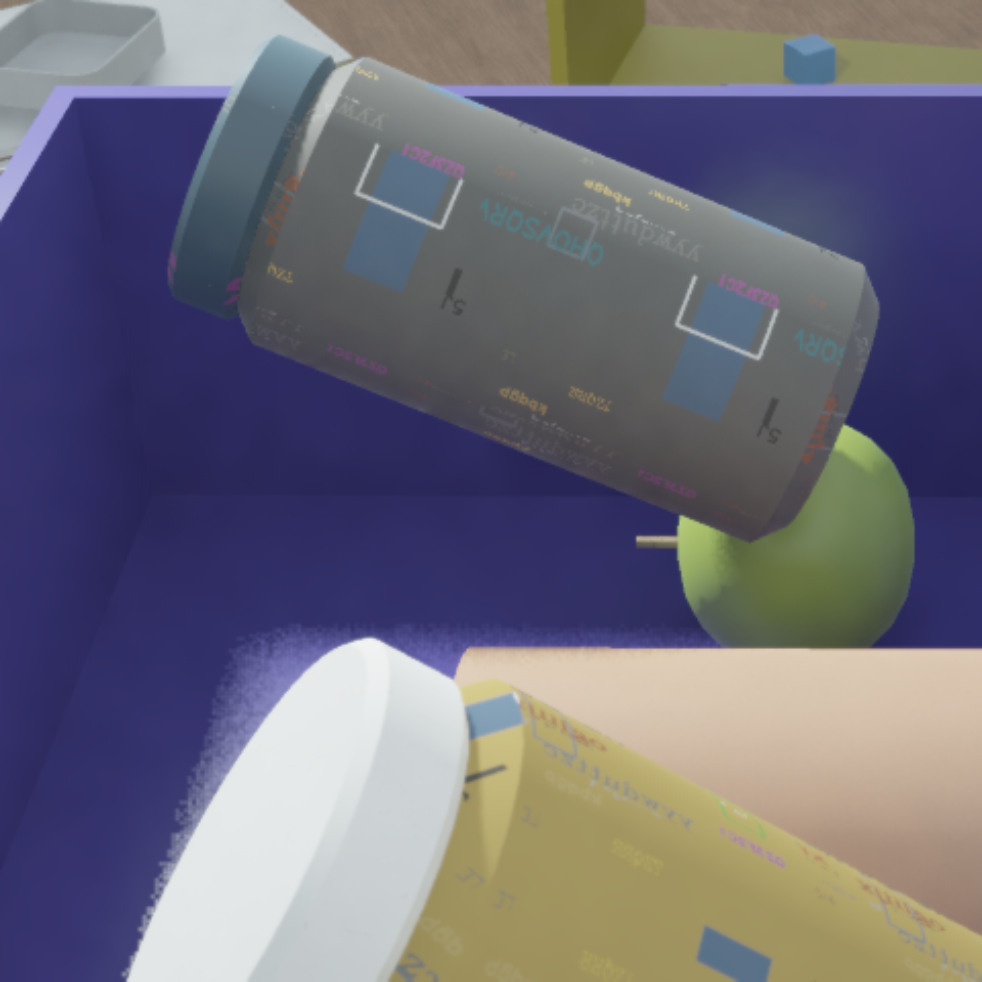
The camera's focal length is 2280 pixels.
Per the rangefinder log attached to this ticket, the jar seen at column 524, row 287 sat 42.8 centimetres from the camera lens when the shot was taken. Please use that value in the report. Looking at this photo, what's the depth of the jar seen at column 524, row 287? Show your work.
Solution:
Distance from the camera = 42.8 cm (your figure)
There's nothing to calculate: the depth is 42.8 cm.
